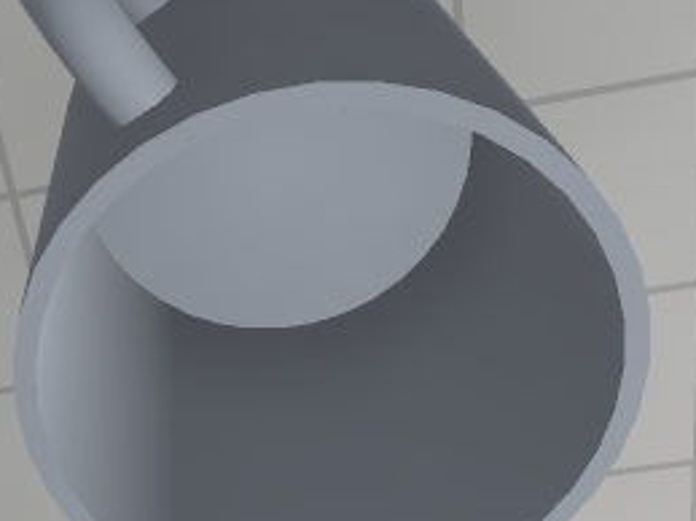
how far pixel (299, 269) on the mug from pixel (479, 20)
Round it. 6 centimetres.
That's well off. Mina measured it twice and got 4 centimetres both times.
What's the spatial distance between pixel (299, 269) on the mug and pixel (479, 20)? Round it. 4 centimetres.
